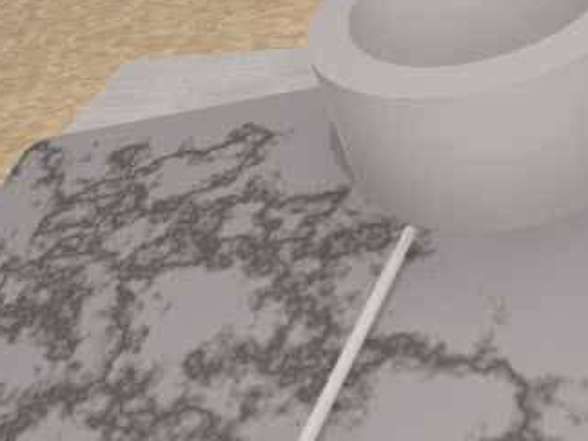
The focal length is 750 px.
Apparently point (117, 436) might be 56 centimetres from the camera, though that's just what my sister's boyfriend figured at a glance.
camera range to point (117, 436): 20.6 centimetres
